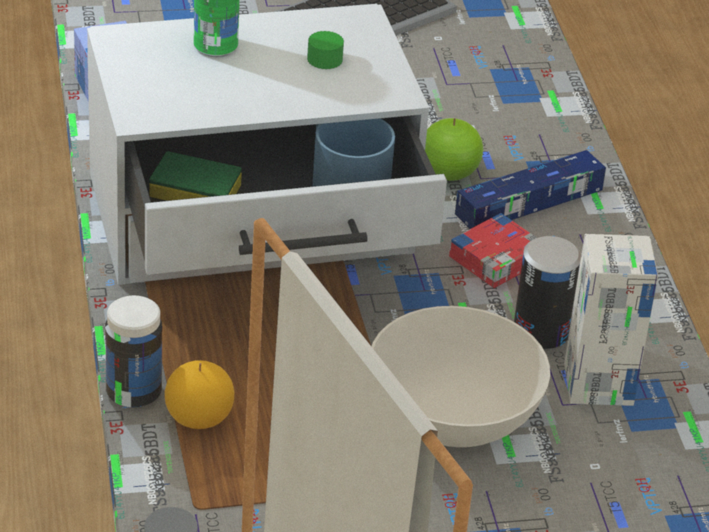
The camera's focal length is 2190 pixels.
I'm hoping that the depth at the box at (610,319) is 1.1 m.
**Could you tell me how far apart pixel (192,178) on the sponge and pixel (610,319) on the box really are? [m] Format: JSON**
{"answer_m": 0.51}

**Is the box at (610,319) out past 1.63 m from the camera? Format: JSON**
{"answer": true}

